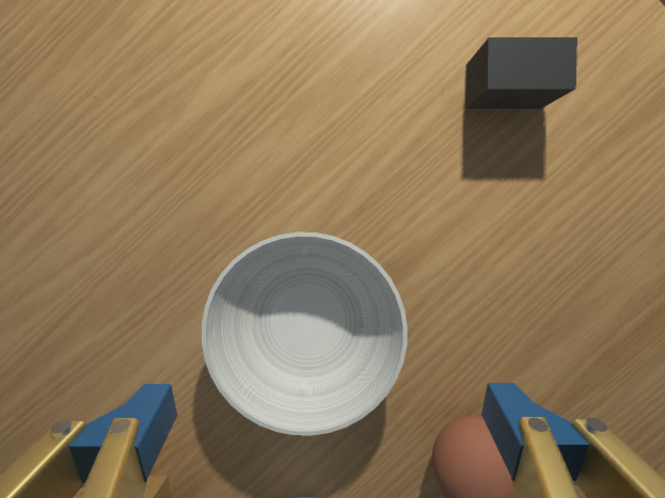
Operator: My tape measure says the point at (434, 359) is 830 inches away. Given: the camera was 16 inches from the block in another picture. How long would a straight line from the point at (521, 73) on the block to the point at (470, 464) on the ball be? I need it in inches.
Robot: 10.4 inches
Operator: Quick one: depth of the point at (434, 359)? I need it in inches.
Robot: 830 inches can't be right. It looks like about 12.1 inches.
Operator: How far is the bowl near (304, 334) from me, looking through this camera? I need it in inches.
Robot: 11.9 inches
